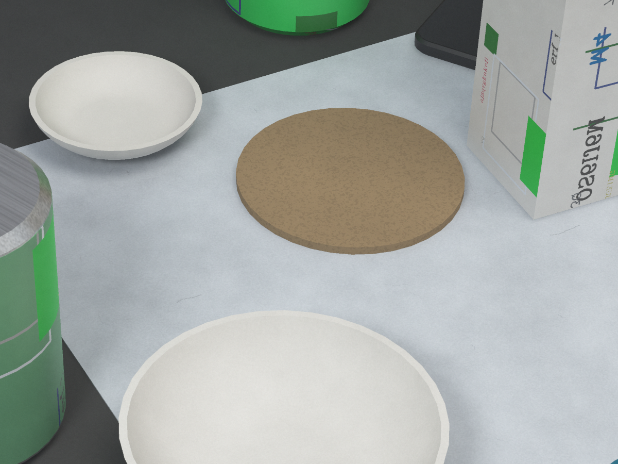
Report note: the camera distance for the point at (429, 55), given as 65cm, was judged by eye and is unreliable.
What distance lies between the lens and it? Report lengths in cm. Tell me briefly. The camera is 90.5 cm from the point at (429, 55).
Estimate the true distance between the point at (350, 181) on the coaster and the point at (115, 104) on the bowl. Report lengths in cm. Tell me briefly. About 12.3 cm apart.
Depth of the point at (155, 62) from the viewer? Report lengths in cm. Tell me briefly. The point at (155, 62) sits about 86.1 cm away.
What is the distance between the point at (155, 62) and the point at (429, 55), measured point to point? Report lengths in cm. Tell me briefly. My estimate is 14 cm.
